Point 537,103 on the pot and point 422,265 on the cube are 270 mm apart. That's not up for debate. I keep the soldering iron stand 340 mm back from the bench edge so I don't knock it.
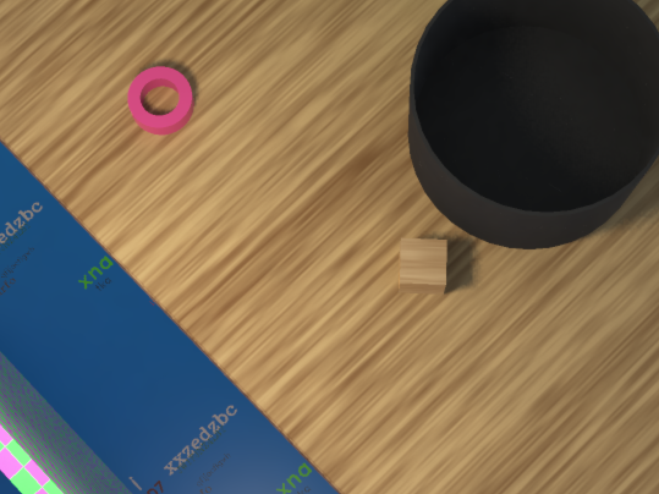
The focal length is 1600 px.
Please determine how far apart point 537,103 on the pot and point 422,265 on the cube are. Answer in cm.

27cm

